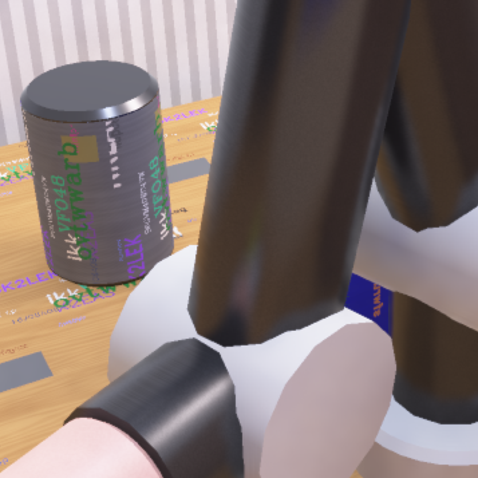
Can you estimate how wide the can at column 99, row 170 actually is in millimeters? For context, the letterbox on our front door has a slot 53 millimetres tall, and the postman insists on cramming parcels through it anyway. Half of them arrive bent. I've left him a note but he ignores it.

71 millimetres

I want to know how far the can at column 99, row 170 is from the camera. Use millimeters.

613 millimetres

